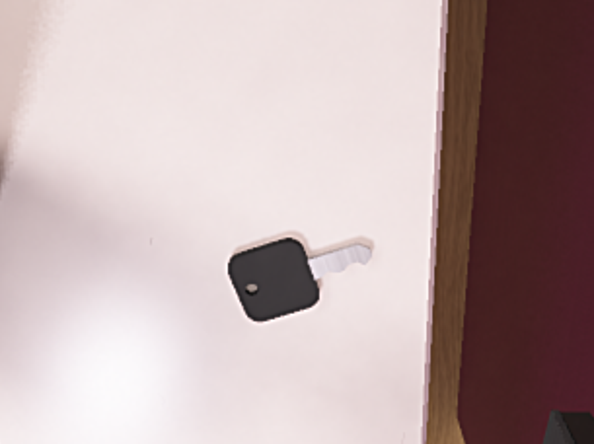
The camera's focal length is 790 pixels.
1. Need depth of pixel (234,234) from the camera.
23.7 centimetres
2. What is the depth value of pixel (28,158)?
22.6 centimetres
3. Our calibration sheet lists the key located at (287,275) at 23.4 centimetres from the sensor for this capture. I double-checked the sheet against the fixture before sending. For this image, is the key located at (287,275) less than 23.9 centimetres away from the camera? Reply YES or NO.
YES
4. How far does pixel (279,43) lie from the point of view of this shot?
20.8 centimetres
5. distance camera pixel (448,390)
136.1 centimetres
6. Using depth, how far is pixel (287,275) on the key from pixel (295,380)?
4.1 centimetres
